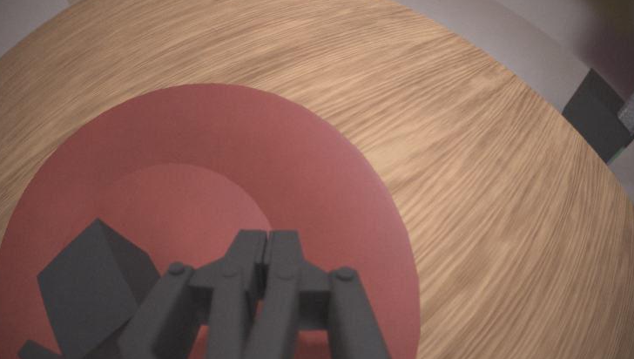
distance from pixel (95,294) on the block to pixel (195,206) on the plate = 6.3 cm.
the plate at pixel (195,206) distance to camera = 11.4 cm.
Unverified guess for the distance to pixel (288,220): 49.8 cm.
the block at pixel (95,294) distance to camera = 5.6 cm.
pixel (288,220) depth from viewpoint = 11 cm.
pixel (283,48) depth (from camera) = 19.4 cm.
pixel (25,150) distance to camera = 13.6 cm.
